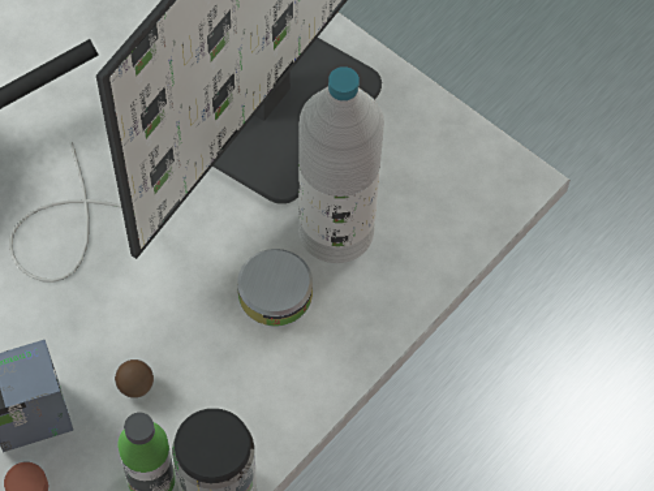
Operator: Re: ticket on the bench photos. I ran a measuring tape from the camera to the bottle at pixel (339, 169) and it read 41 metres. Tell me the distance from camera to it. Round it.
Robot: That 41 metres doesn't fit this picture. I'd estimate 1.7 metres.
